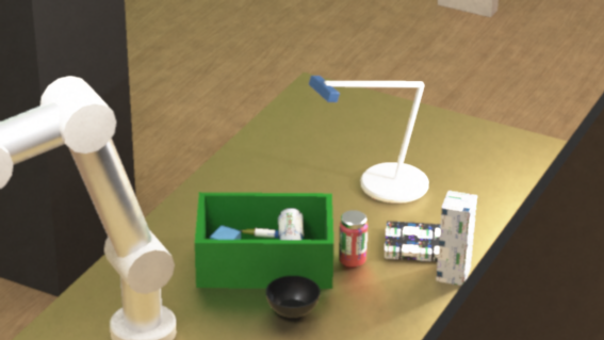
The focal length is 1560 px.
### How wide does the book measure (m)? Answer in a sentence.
The width of the book is 0.12 m.

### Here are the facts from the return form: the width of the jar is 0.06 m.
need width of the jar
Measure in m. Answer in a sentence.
The width across the jar works out to 0.06 m.

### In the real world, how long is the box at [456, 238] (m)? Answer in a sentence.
Along its longest axis, the box at [456, 238] measures 0.21 m.

